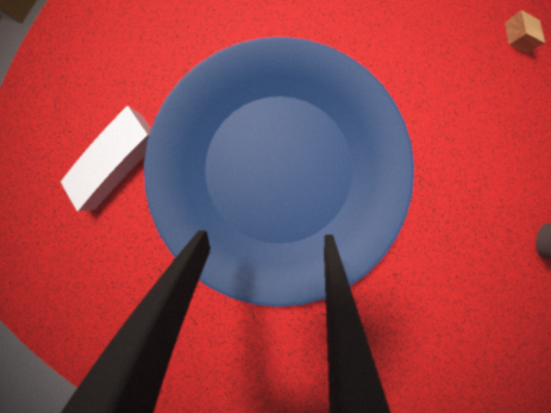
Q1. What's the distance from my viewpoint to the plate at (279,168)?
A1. 20.5 centimeters.

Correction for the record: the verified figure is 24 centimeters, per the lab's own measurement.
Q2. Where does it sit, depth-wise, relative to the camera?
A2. 24 centimeters.

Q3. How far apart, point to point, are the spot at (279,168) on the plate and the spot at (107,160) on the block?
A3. 14.9 centimeters.

